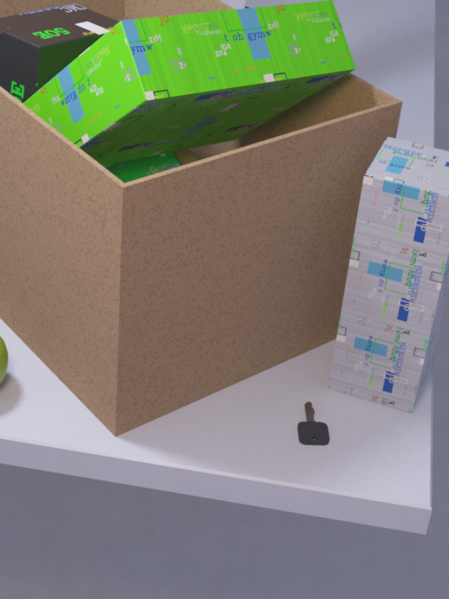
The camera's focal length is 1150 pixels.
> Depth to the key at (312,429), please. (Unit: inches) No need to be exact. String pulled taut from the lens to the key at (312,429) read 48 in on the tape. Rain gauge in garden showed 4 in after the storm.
48 in
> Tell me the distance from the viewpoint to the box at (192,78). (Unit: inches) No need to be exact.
43 in
